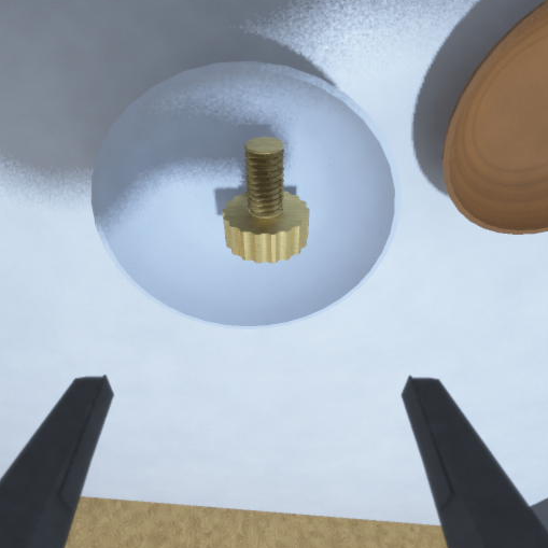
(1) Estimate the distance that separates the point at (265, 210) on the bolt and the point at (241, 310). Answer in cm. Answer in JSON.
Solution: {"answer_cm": 8.1}
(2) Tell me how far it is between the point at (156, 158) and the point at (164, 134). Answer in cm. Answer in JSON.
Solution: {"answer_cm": 1.6}
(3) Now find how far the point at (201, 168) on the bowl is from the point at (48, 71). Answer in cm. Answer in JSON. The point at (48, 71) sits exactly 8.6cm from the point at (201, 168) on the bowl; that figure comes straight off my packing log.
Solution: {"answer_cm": 8.6}
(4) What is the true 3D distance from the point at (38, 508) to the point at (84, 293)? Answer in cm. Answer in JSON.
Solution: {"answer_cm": 23.2}
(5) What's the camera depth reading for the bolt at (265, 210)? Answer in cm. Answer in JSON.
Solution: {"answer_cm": 19.9}
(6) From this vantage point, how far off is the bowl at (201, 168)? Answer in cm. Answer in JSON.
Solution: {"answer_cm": 21.9}
